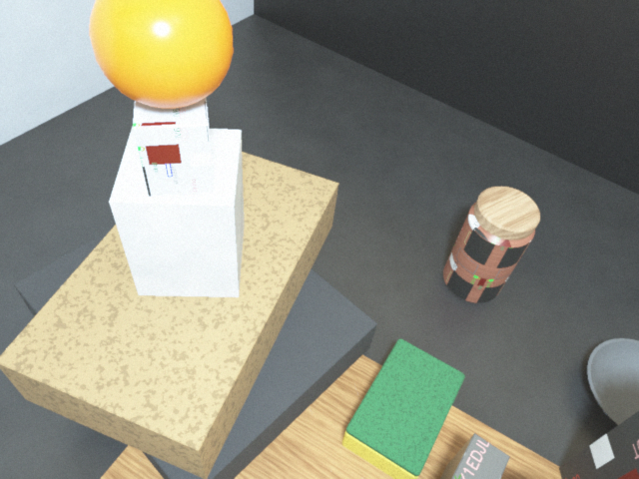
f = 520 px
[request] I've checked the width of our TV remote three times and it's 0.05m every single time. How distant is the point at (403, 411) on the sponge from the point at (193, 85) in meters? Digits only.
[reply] 0.3
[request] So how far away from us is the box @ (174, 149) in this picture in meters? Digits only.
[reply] 0.29
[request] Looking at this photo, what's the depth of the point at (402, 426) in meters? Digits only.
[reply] 0.41
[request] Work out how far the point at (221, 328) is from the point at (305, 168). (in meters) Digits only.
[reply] 0.32
